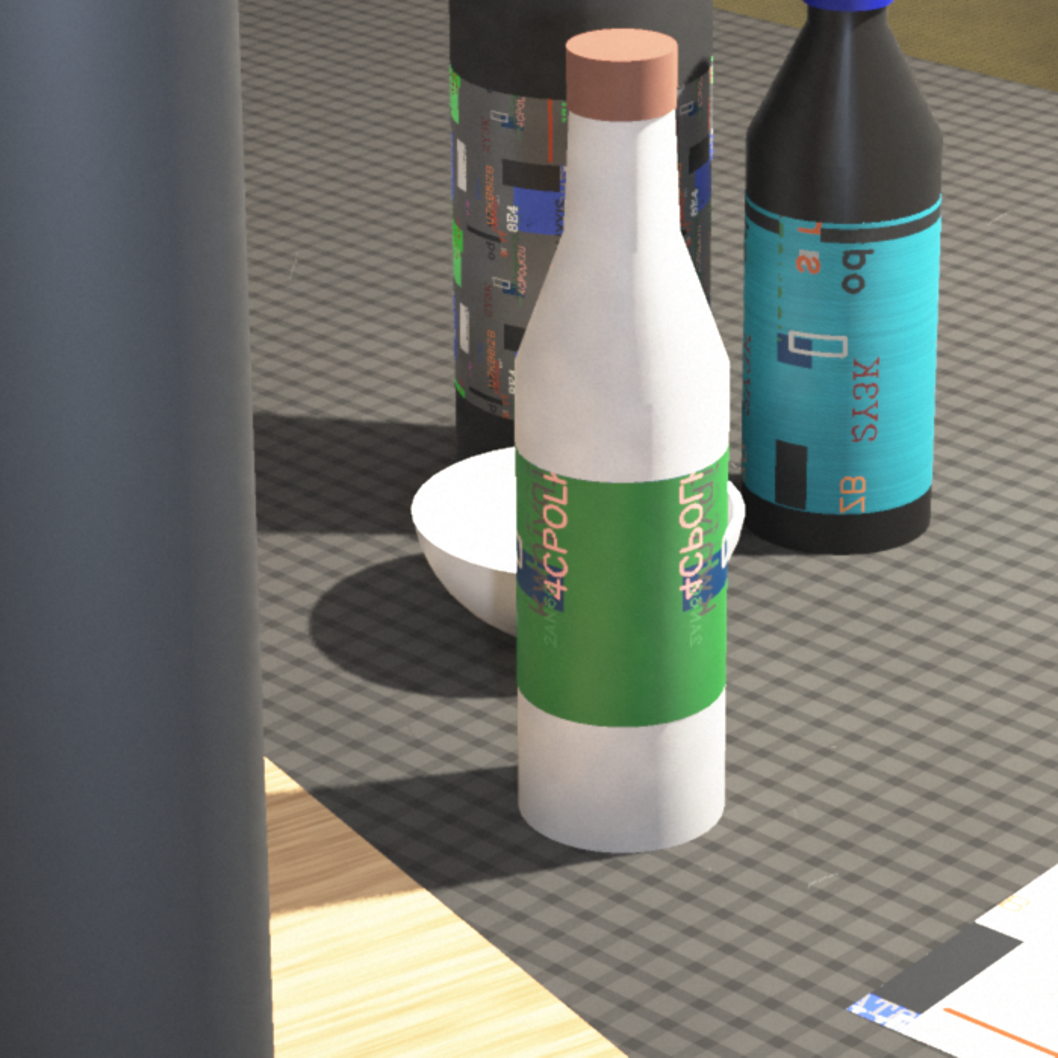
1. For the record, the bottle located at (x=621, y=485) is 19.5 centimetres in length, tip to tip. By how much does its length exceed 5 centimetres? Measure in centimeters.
14.5 centimetres
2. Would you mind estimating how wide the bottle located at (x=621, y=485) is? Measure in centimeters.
4.9 centimetres
